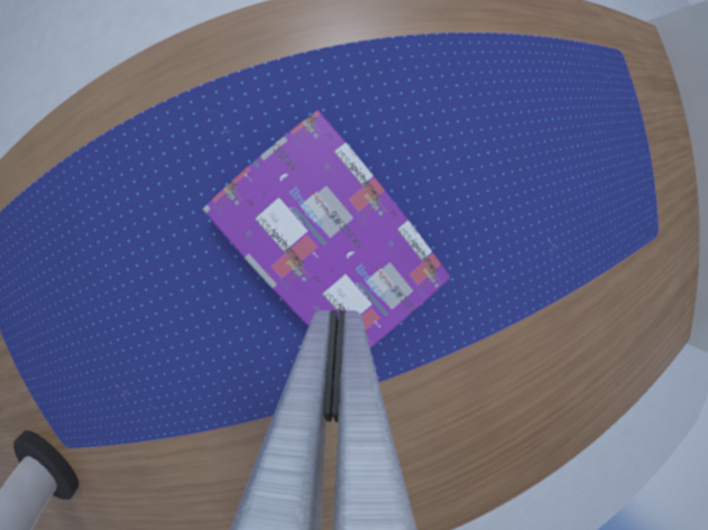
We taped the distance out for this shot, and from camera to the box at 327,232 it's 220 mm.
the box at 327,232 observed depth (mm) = 220
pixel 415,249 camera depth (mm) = 233
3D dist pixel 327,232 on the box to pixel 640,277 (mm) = 490
